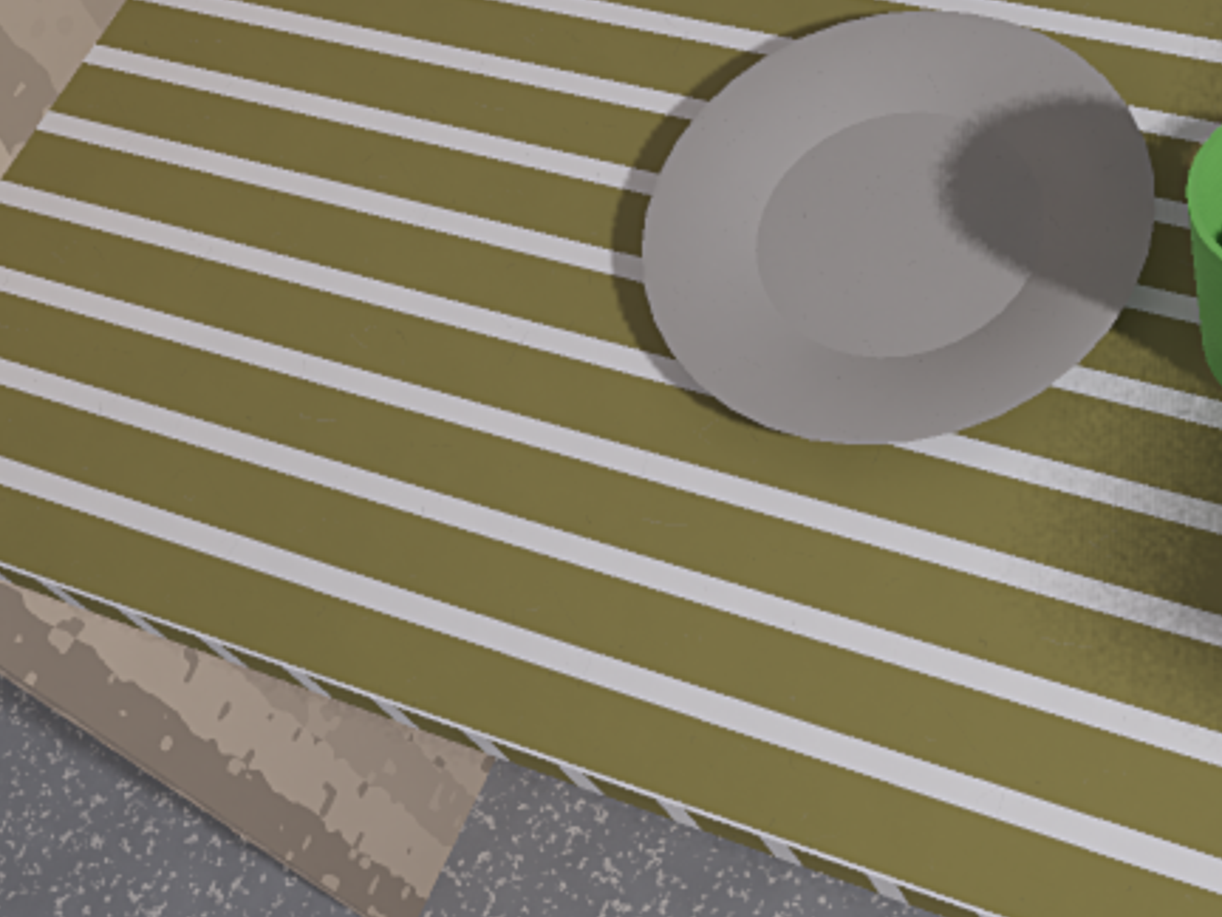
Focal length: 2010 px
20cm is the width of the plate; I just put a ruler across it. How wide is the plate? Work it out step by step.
True size = 20.0 cm, as given
So the width is 20.0 cm.
